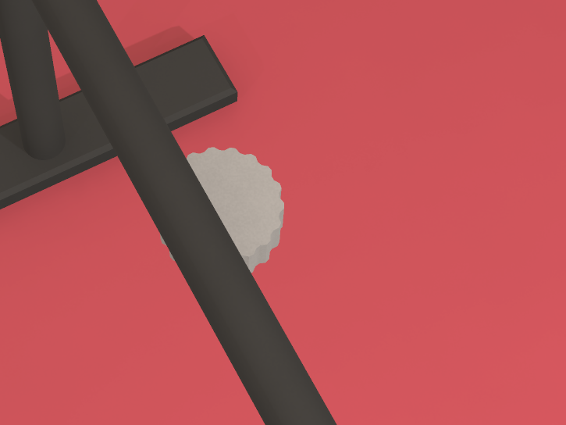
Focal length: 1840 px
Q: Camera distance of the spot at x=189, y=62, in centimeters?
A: Roughly 75.5 cm
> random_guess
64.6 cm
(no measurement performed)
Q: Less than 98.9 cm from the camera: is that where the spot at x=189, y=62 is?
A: Yes
